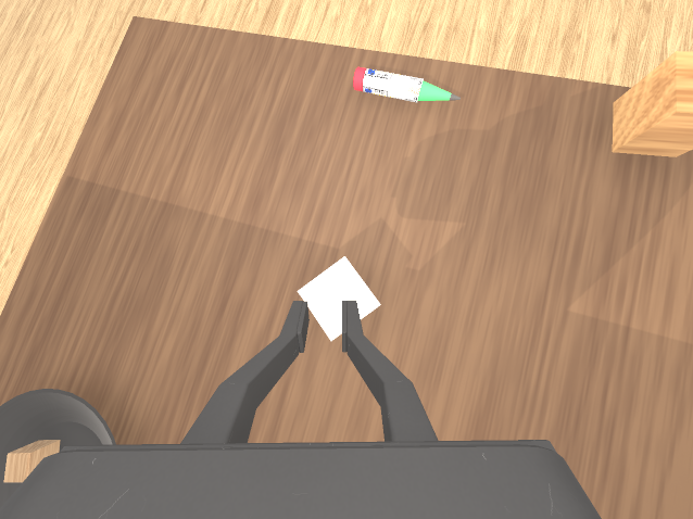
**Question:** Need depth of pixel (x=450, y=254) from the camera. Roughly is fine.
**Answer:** Roughly 9 inches.

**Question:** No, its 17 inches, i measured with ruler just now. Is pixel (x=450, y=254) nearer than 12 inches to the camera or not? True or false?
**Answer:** False.

